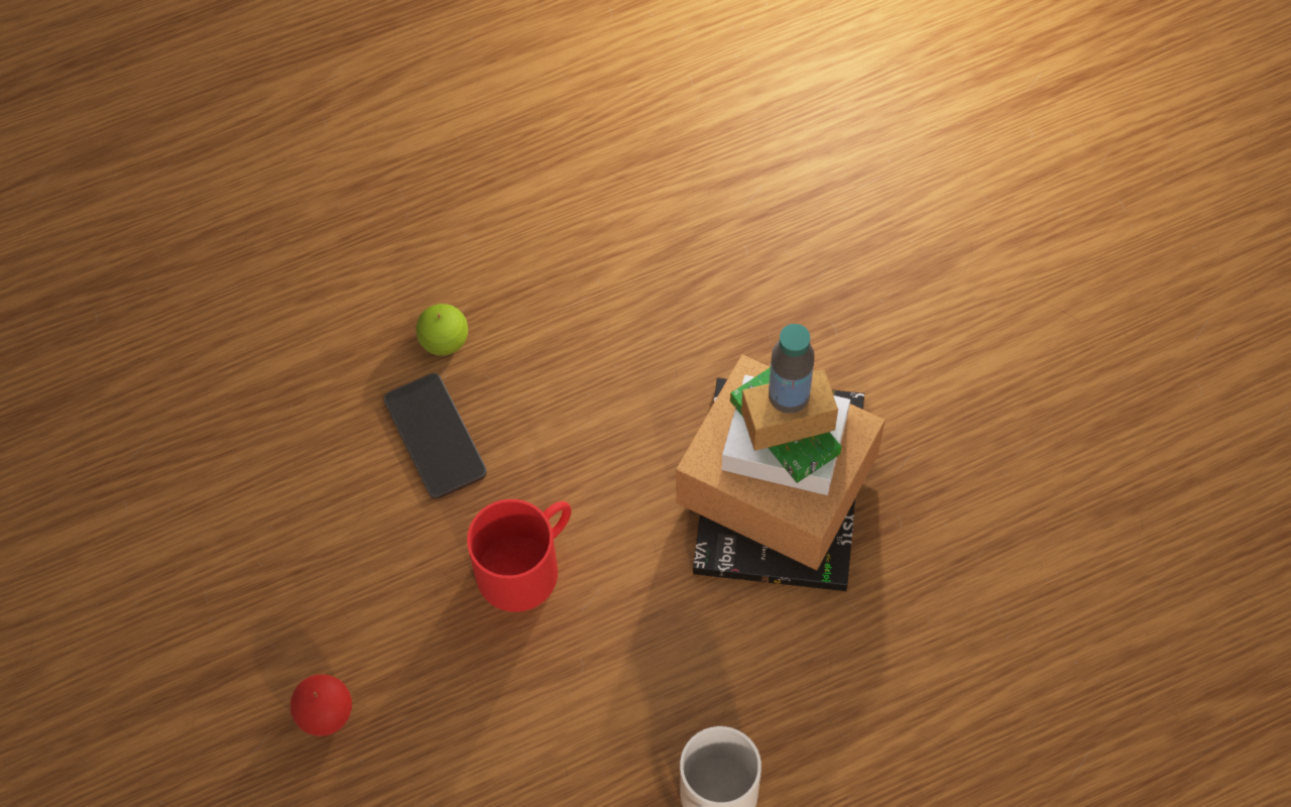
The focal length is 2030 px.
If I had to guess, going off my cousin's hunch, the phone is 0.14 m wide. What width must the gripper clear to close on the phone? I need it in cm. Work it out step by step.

Depth: about 230.6 cm
Opposite edges: (406, 449), (462, 422)
Size in the image = sqrt((462 - 406)^2 + (449 - 422)^2) = 62 px
Physical size = depth * size in the image / focal length = 230.6 * 62 / 2030 = 7.0 cm
